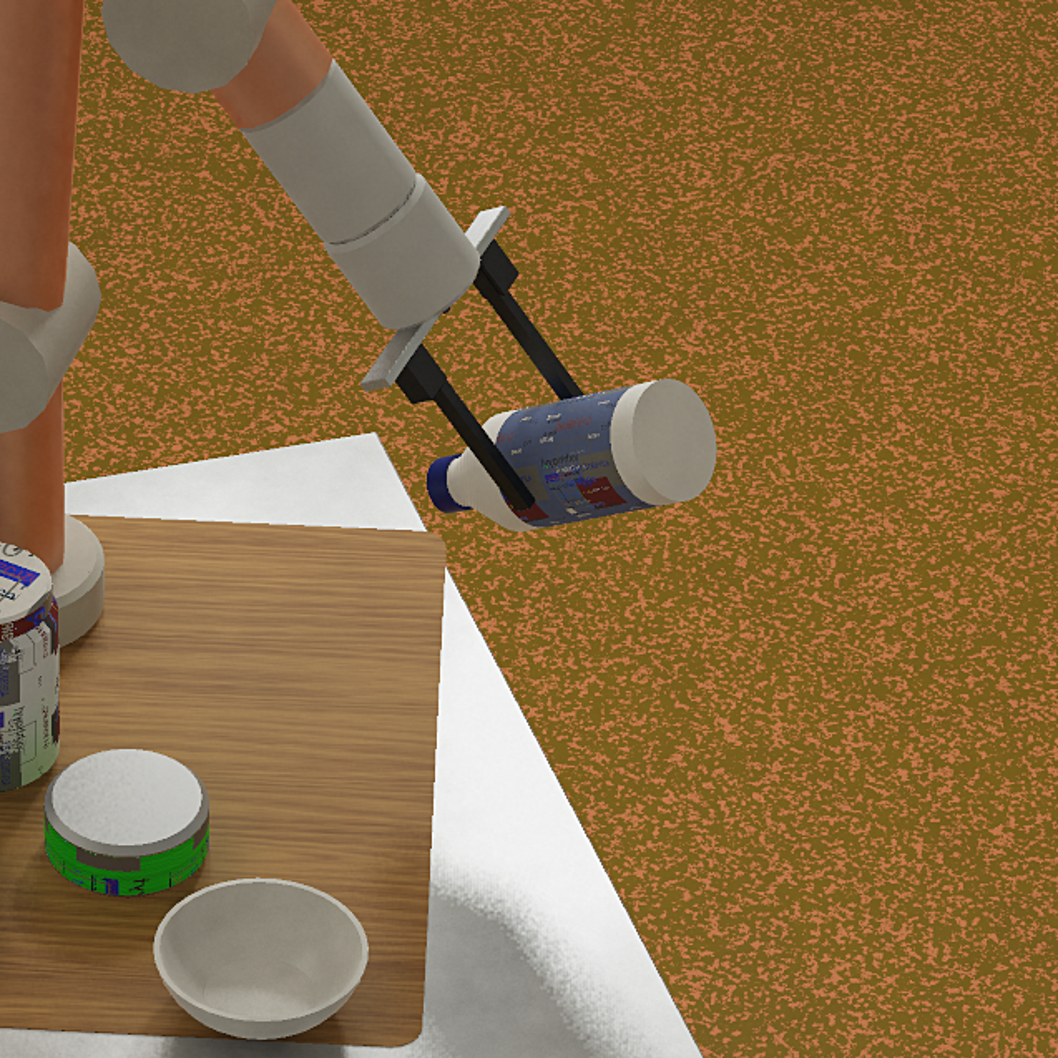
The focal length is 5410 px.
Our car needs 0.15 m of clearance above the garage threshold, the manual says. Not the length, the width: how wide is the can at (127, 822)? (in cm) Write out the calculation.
Distance from the camera ~ 276.9 cm
Endpoints: (45, 822), (208, 822)
Size in pixels = 208 - 45 = 163 px
Real size = distance from the camera * size in pixels / focal length = 276.9 * 163 / 5410 = 8.3 cm
